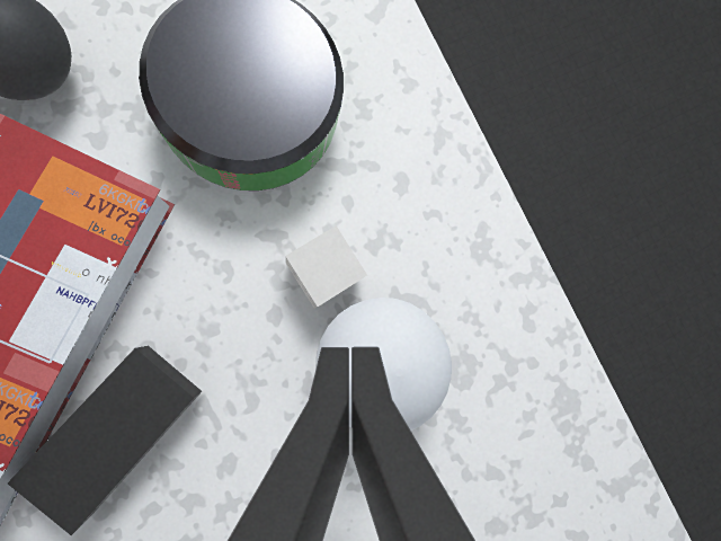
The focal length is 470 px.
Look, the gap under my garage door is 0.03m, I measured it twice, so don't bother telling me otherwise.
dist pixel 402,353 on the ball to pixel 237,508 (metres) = 0.11
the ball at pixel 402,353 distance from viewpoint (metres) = 0.17
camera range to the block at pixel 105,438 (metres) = 0.19
